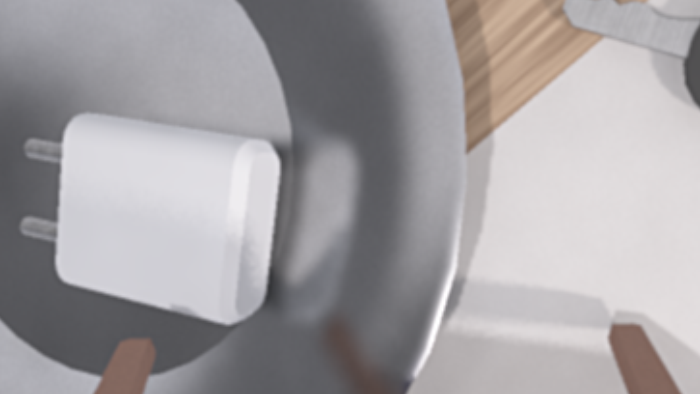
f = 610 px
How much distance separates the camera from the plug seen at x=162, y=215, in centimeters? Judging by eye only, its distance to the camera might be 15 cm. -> ~13 cm
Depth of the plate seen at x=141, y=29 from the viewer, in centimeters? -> ~15.3 cm
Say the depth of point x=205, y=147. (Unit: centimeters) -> ~12.7 cm
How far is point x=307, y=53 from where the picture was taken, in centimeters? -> ~13.2 cm
